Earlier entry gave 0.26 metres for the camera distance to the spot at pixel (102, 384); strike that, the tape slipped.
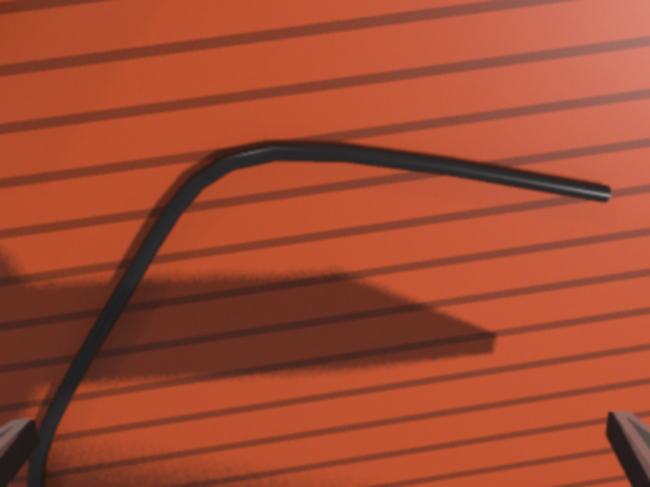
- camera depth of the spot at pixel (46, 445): 0.145 metres
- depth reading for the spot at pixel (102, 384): 0.142 metres
